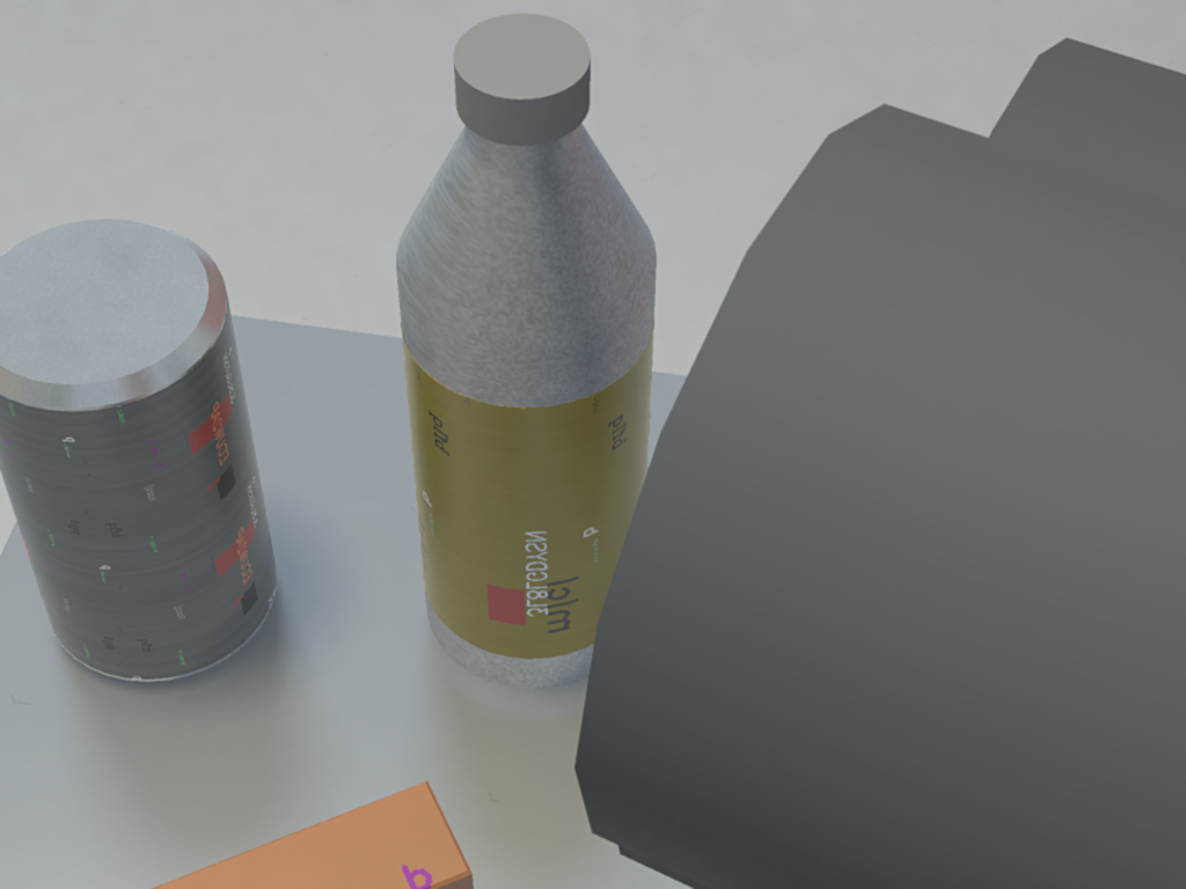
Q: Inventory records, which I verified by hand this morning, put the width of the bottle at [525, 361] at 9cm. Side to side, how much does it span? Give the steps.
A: Actual size ≈ 9.0 cm (your figure)
No estimate is needed, so the answer is 9.0 cm.
